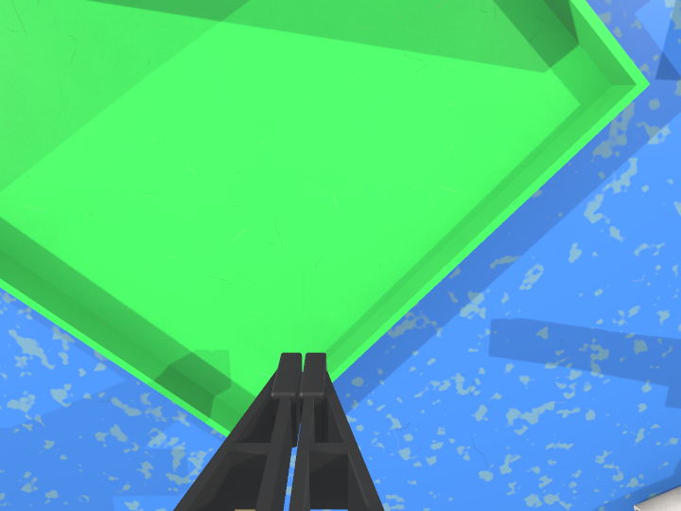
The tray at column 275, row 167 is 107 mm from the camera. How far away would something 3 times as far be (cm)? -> 32.1cm
